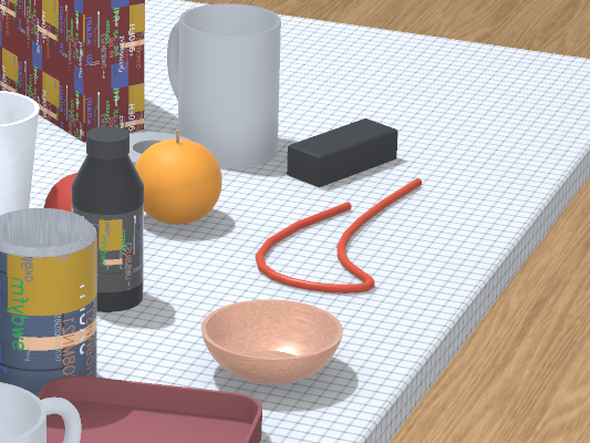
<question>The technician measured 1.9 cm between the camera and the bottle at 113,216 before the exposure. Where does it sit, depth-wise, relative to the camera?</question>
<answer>Roughly 1.95 metres. The 1.9 cm figure must have the wrong number or unit.</answer>
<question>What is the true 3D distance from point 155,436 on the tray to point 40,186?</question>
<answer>Approximately 0.44 metres.</answer>
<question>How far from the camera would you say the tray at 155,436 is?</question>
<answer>Approximately 1.8 metres.</answer>
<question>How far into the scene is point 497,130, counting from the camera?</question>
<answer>Approximately 2.33 metres.</answer>
